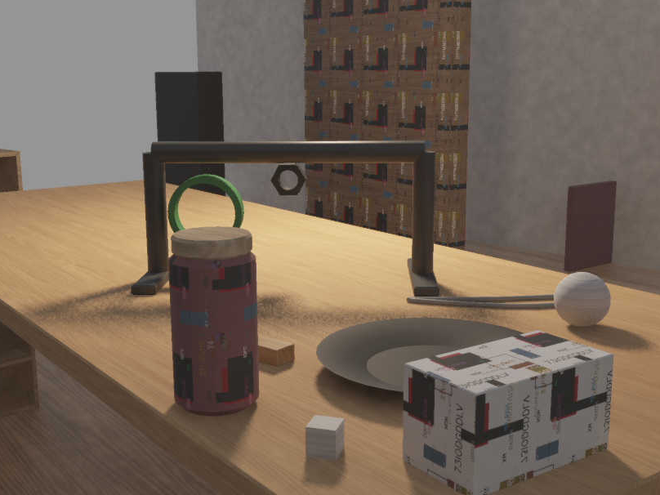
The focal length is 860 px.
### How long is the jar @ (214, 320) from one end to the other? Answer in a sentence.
I make the jar @ (214, 320) about 14.7 centimetres.

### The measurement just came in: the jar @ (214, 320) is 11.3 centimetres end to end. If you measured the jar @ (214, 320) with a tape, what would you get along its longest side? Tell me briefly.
11.3 centimetres.

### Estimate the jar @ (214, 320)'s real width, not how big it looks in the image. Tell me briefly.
5.1 centimetres wide.

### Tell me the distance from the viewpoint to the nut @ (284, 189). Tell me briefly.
Depth: 83.4 centimetres.

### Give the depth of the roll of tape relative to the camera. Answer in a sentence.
The depth is 81.8 centimetres.

